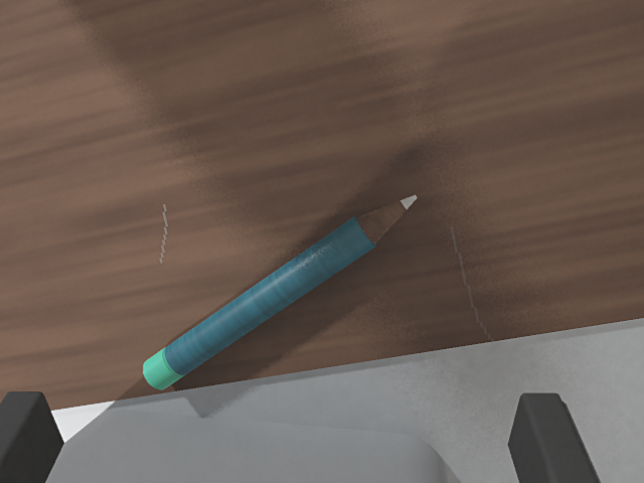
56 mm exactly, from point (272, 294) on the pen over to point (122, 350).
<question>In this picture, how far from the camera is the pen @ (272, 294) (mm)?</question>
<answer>Depth: 152 mm.</answer>
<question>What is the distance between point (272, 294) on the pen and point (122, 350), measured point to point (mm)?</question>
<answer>I get 56 mm.</answer>
